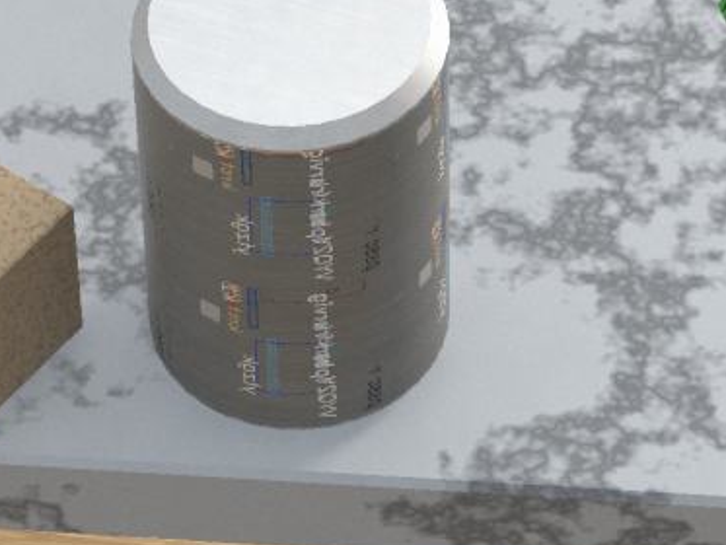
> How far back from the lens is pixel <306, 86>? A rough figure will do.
1.3 m
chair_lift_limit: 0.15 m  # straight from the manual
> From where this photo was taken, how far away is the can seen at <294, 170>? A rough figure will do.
1.3 m
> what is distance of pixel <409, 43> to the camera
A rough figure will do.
1.3 m
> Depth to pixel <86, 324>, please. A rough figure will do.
1.4 m
